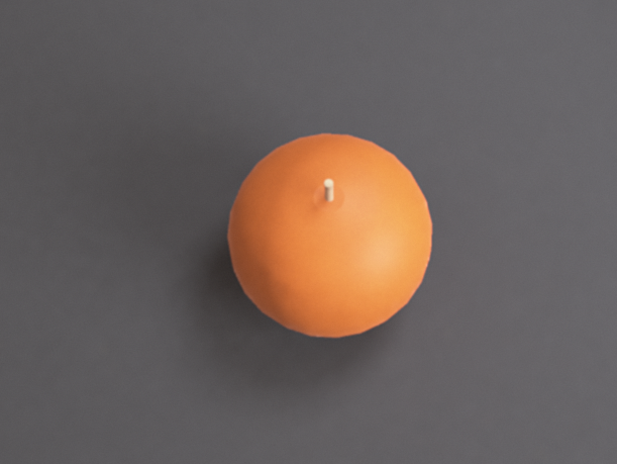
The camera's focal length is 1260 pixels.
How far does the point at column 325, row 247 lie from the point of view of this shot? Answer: 0.362 m
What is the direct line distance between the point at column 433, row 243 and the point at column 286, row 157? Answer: 0.071 m
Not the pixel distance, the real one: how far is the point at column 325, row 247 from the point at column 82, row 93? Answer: 0.131 m
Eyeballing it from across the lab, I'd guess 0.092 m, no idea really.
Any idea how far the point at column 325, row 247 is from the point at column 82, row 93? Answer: 0.131 m
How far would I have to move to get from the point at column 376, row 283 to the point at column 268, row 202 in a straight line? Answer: 0.039 m
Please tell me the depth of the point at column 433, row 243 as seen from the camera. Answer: 0.421 m
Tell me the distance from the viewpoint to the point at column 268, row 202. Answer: 0.369 m
